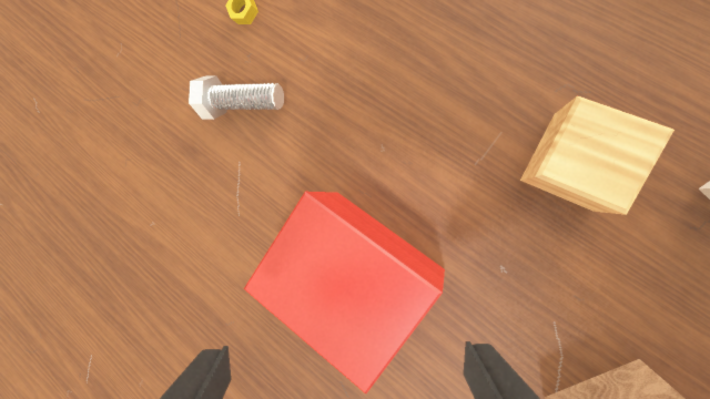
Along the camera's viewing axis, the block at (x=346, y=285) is 5 inches out.
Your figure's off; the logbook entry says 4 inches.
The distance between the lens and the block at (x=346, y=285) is 4 inches.
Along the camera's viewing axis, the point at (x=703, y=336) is 4 inches out.
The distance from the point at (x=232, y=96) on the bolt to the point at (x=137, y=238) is 3 inches.
